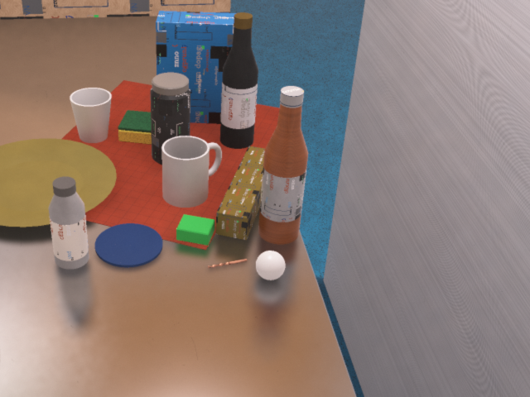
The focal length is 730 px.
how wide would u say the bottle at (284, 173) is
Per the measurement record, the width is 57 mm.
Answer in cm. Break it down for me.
Physical size ≈ 5.7 cm (your figure)
Answer: 5.7 cm
